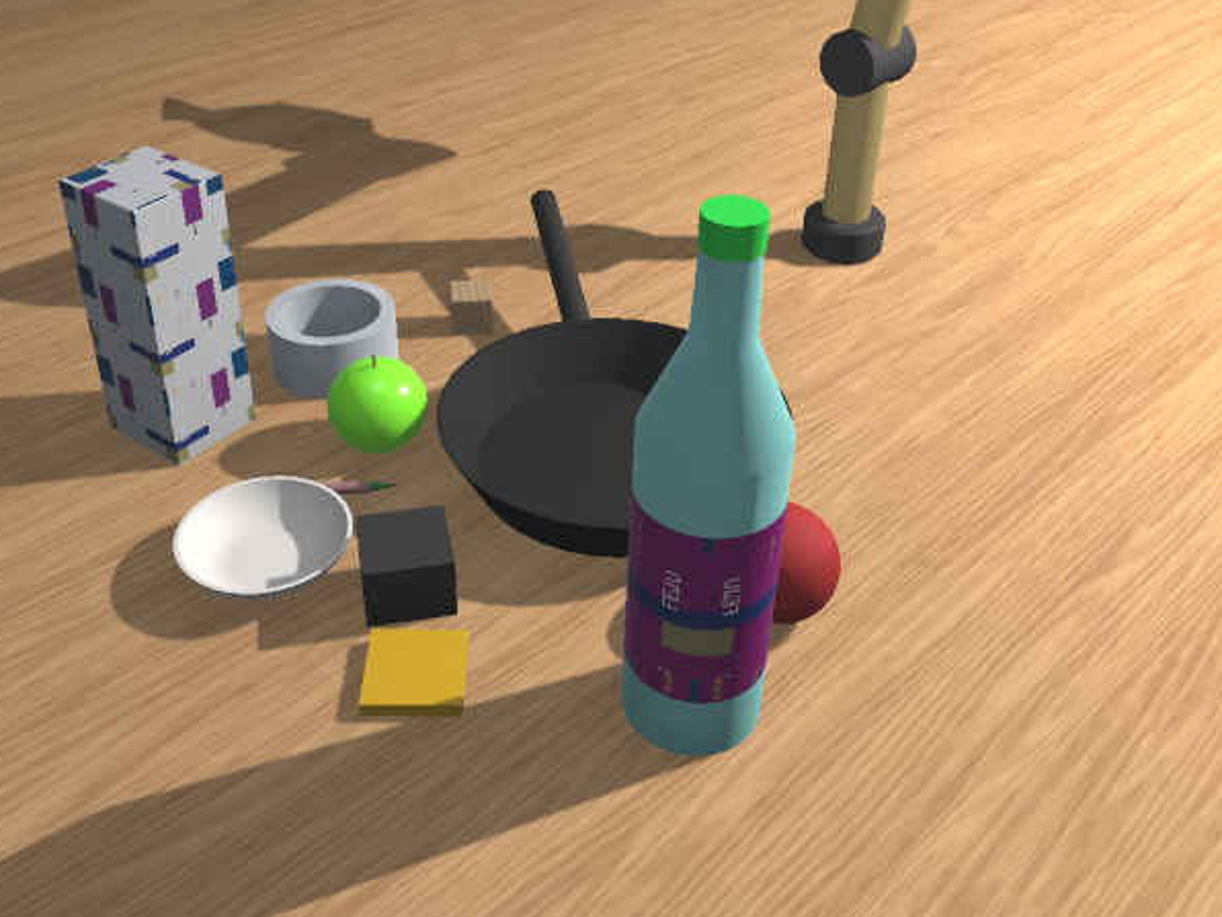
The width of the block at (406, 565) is 53mm.
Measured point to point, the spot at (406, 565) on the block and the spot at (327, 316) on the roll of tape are 323mm apart.
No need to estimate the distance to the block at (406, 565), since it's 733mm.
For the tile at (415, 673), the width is 55mm.
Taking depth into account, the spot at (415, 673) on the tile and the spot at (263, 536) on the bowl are 161mm apart.
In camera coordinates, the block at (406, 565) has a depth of 733mm.
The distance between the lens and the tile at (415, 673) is 705mm.
